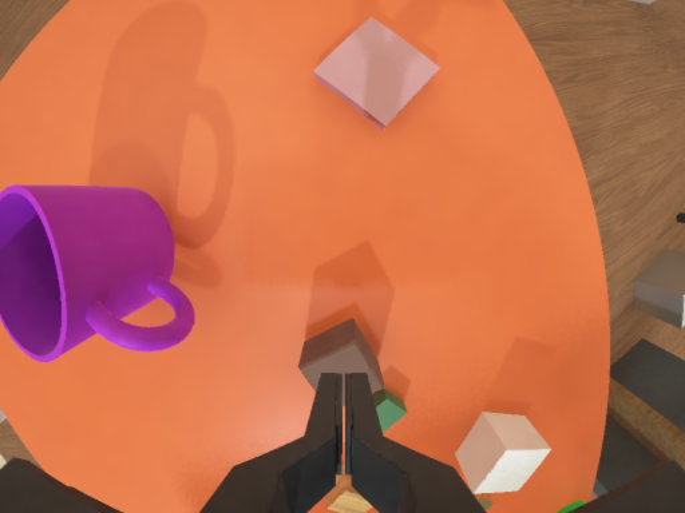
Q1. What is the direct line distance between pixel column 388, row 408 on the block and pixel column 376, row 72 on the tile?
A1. 18.6cm

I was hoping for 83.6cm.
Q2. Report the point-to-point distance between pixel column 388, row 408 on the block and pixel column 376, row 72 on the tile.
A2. 18.6cm

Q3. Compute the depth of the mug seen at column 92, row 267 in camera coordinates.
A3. 9cm

